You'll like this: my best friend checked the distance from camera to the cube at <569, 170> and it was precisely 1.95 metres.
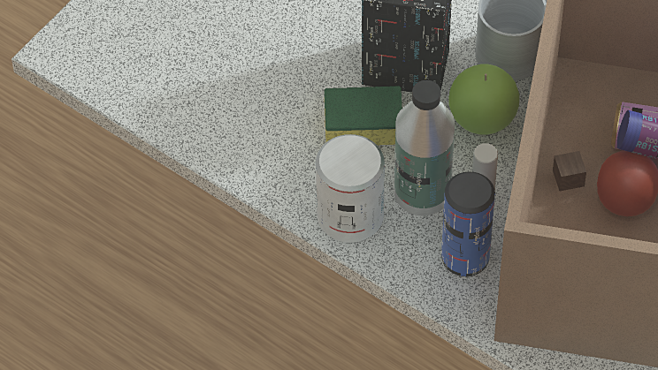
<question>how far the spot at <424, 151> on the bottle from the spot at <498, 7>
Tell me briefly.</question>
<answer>Straight line: 0.2 metres.</answer>
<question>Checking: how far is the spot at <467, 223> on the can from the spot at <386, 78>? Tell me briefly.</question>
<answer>0.2 metres</answer>
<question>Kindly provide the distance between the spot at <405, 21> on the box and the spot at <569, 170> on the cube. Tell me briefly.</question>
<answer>Straight line: 0.18 metres.</answer>
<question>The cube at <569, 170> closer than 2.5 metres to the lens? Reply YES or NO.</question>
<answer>YES</answer>
